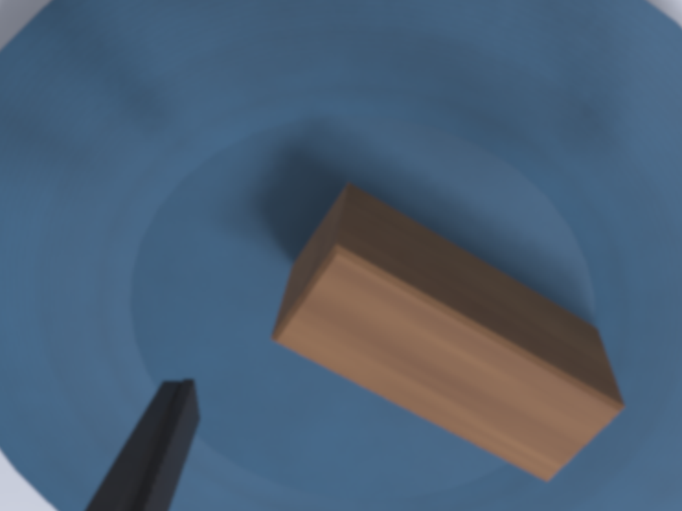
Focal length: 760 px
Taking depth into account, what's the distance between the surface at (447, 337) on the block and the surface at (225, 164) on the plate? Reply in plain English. approx 76 millimeters
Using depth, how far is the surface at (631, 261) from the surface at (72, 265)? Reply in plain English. Around 157 millimeters, point to point.
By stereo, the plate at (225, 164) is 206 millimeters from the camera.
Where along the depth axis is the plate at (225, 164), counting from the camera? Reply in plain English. 206 millimeters, as you mentioned.
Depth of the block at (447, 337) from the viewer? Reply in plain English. The depth is 182 millimeters.
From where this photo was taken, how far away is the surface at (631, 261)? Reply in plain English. The depth is 205 millimeters.
